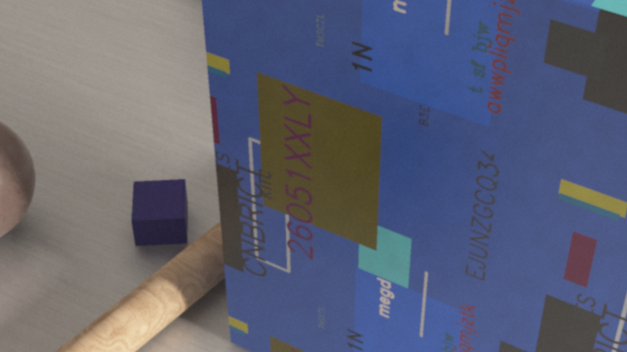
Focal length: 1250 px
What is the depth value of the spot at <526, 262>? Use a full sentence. The camera sees the spot at <526, 262> at a depth of 478 mm.
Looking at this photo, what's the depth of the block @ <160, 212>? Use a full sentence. The camera depth at the block @ <160, 212> is 662 mm.
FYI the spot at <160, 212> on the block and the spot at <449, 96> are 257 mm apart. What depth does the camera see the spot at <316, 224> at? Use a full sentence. The camera sees the spot at <316, 224> at a depth of 529 mm.
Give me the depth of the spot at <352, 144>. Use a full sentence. The camera is separated from the spot at <352, 144> by 486 mm.
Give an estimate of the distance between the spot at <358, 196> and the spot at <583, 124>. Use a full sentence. Taking depth into account, the spot at <358, 196> and the spot at <583, 124> are 112 mm apart.
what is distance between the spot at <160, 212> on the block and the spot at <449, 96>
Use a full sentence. The distance from the spot at <160, 212> on the block to the spot at <449, 96> is 257 mm.
